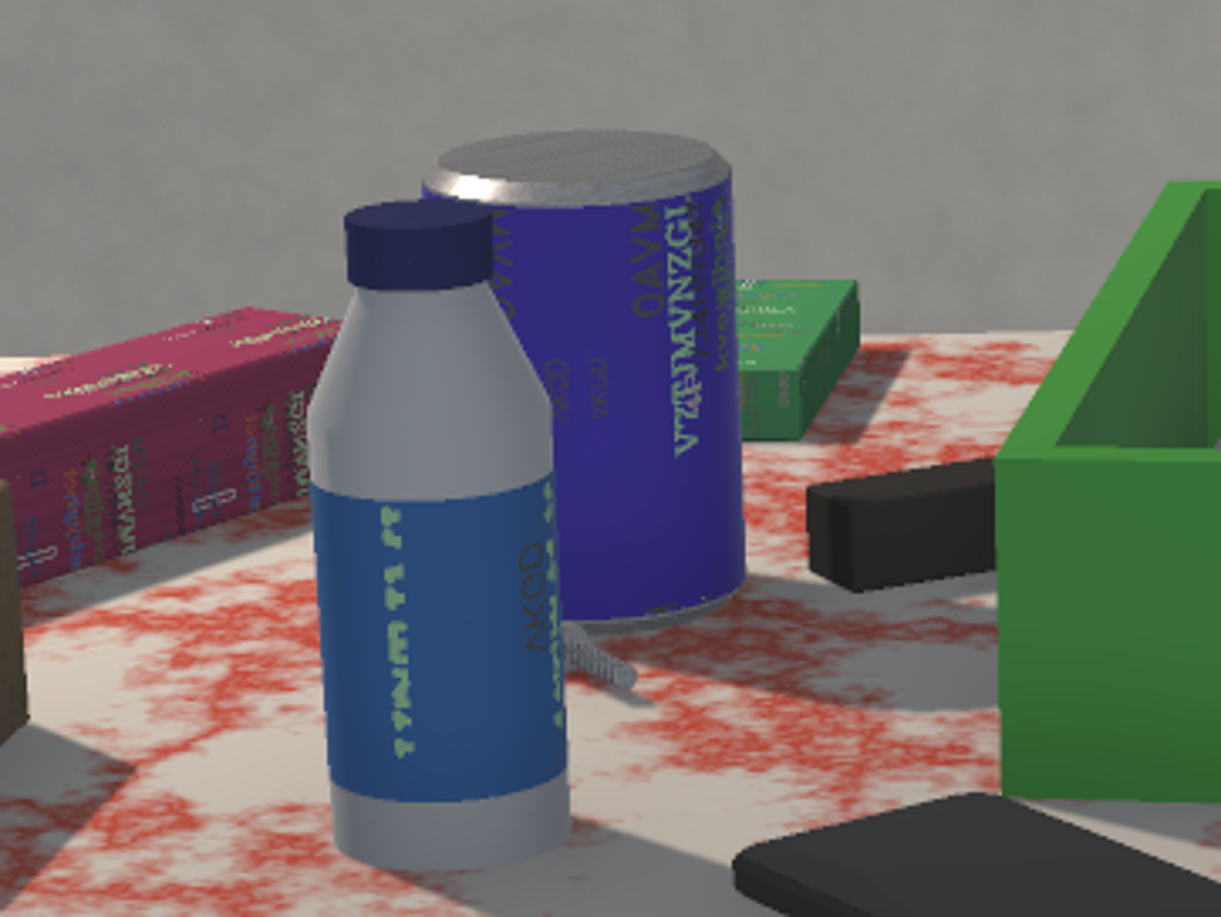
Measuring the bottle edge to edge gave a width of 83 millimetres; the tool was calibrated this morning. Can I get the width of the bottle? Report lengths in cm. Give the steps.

Actual size ~ 8.3 cm (as stated)
So the width is 8.3 cm.
